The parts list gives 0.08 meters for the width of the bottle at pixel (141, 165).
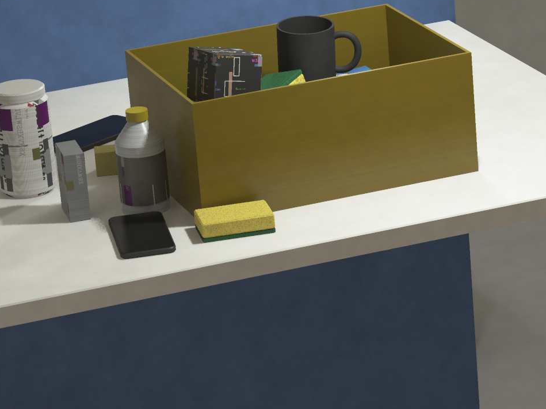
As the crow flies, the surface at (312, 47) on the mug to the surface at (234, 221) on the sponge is 0.39 meters.
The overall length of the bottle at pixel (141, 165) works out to 0.17 meters.
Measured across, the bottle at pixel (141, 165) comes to 0.08 meters.
